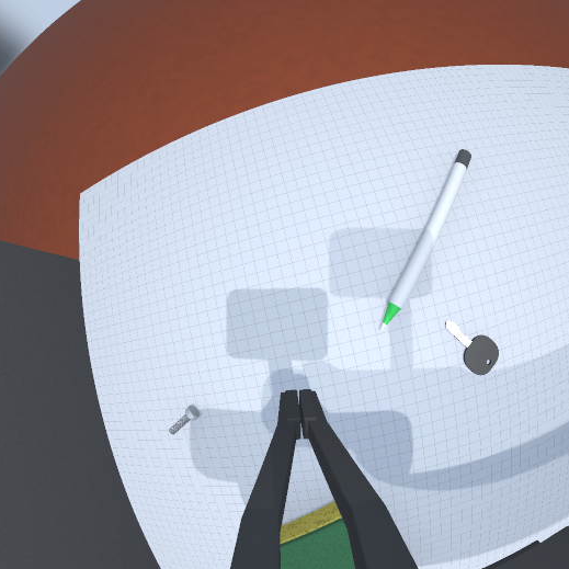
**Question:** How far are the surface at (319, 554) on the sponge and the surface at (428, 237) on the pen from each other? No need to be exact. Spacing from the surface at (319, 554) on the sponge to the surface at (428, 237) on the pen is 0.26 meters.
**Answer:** 0.26 meters

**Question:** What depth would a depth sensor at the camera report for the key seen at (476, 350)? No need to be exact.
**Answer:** around 0.2 meters

